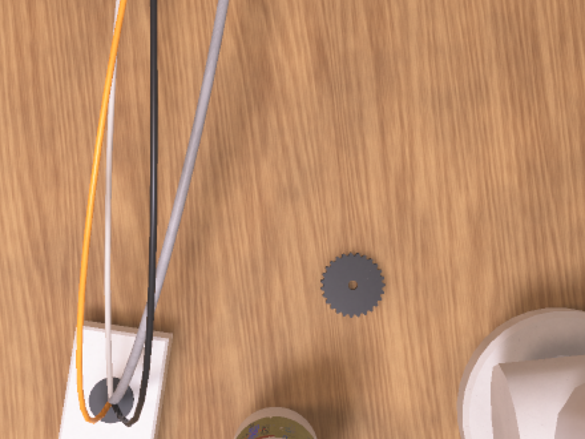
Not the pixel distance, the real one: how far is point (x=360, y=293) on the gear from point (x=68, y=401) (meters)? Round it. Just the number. 0.21
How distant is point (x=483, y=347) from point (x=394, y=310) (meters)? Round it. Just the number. 0.07
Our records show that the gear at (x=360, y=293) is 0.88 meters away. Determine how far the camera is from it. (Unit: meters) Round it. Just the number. 0.88
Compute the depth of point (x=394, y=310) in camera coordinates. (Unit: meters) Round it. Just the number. 0.89
